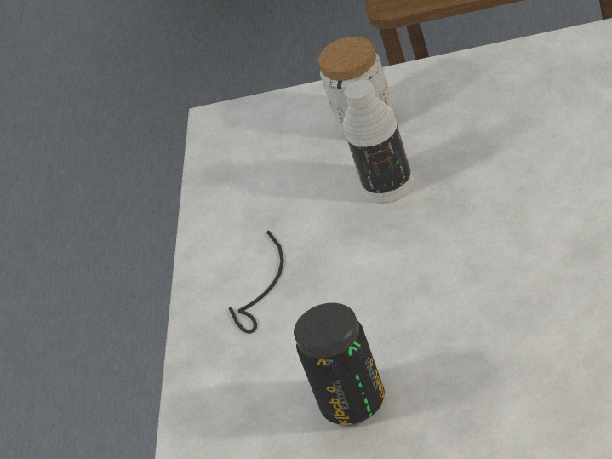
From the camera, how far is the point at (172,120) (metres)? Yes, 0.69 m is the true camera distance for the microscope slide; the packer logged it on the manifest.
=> 3.66 m.
